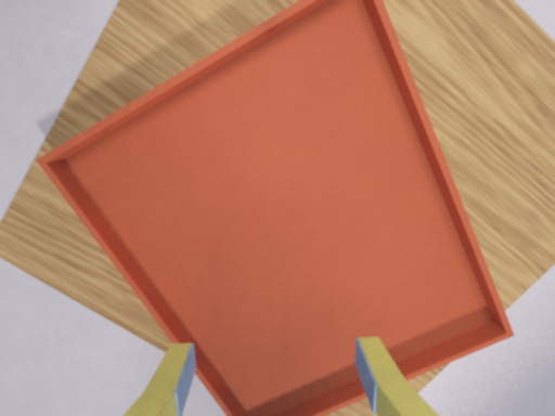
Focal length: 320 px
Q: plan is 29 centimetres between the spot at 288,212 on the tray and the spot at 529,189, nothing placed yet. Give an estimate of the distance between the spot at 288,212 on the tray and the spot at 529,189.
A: ~19.4 centimetres.
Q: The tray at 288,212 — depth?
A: ~25.5 centimetres.
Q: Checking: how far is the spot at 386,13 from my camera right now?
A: ~20.1 centimetres.
